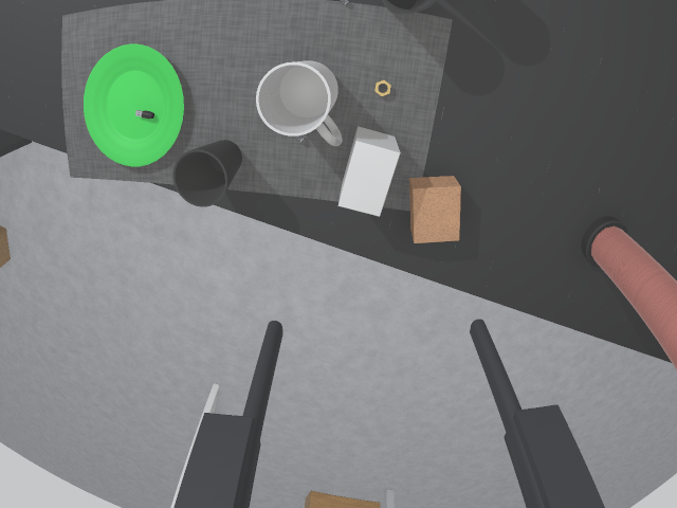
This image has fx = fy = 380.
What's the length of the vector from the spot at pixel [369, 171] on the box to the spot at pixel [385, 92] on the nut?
roughly 11.9 cm
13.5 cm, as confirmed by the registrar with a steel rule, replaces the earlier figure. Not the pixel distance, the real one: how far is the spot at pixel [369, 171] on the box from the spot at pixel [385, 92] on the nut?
I get 13.5 cm.
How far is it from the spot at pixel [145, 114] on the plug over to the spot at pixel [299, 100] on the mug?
I get 25.8 cm.
